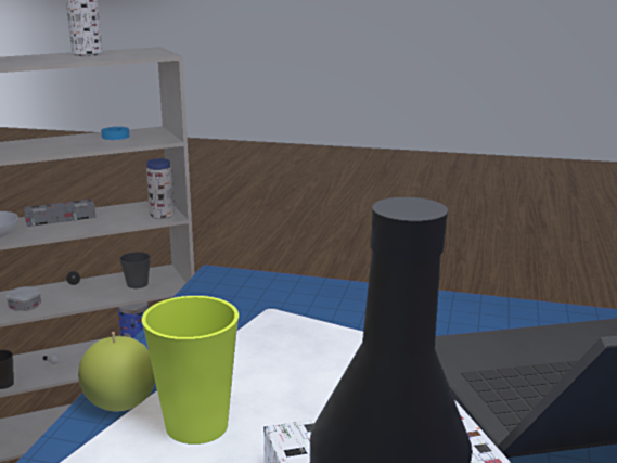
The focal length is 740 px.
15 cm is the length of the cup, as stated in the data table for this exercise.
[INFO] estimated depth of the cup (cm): 69
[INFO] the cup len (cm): 15
